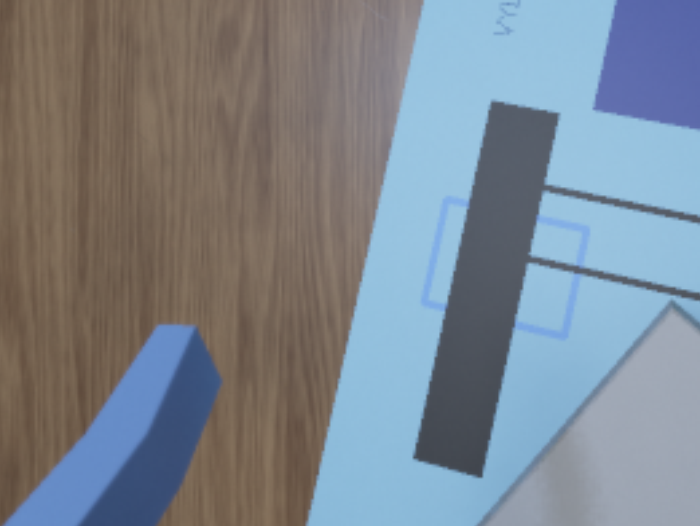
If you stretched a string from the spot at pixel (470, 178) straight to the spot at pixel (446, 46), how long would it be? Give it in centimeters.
About 4.4 cm.

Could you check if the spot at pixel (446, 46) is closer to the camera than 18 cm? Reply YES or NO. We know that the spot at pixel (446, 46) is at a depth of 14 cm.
YES.

